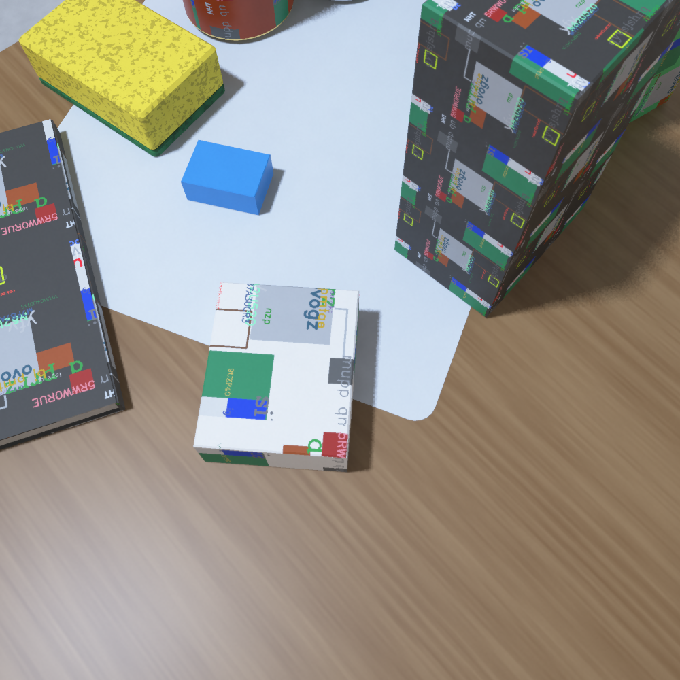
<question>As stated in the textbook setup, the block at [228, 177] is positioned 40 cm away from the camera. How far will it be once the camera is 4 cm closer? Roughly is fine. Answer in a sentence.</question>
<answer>That comes to 36 cm.</answer>
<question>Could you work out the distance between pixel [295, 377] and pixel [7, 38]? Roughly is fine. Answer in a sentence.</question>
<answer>From pixel [295, 377] to pixel [7, 38] it is 172 cm.</answer>
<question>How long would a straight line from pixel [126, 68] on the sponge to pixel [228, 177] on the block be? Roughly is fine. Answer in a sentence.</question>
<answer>Taking depth into account, pixel [126, 68] on the sponge and pixel [228, 177] on the block are 9 cm apart.</answer>
